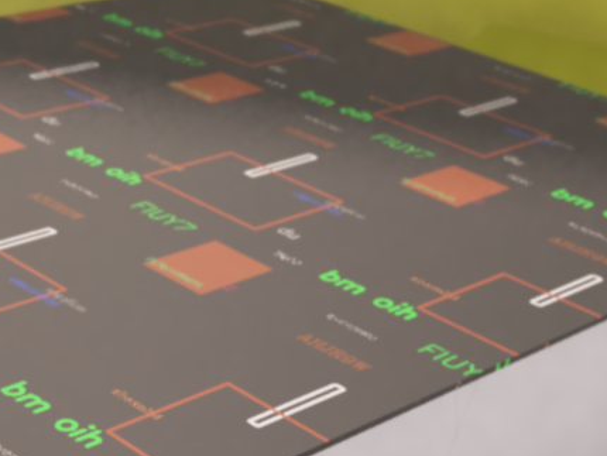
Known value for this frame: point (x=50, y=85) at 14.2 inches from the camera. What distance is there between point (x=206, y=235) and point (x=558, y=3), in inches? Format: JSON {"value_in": 8.4}
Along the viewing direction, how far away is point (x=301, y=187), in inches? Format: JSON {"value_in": 12.6}
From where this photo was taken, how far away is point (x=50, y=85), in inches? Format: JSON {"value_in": 14.2}
